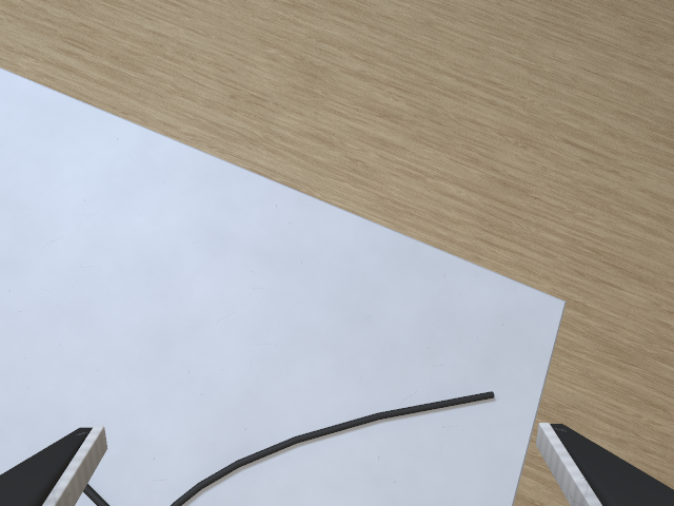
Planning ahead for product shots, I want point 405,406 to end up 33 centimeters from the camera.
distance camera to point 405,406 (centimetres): 41.4
